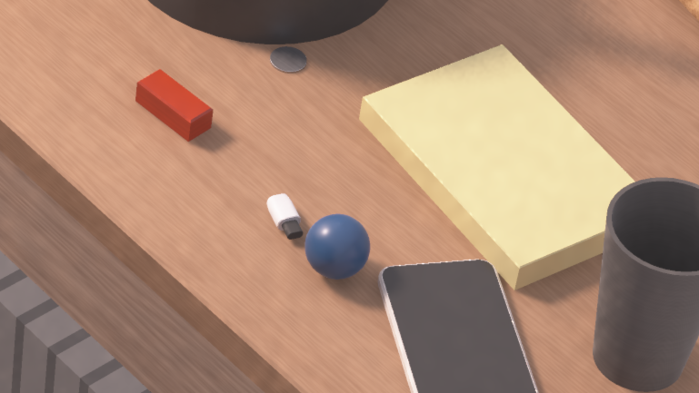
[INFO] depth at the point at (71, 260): 3.09 metres
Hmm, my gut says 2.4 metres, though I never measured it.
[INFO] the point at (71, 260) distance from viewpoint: 3.09 metres
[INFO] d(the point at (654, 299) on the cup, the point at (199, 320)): 0.28 metres
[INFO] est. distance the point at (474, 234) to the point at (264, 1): 0.22 metres
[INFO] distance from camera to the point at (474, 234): 1.94 metres
